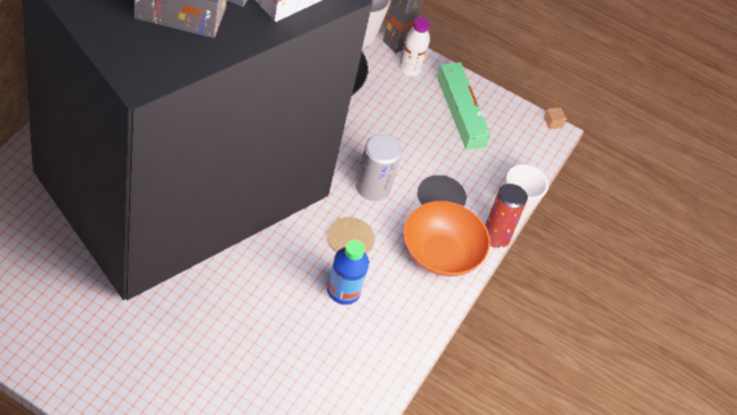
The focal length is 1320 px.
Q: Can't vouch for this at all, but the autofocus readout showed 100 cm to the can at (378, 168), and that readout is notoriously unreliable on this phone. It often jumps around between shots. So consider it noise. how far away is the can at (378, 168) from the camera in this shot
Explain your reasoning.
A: Actual span ≈ 6.4 cm
Opposite edges: (360, 163), (395, 172)
Span in the image = √((395 − 360)² + (172 − 163)²) = 36 px
Depth = focal length × actual span / span in the image = 1320 × 6.4 / 36 = 234.7 cm
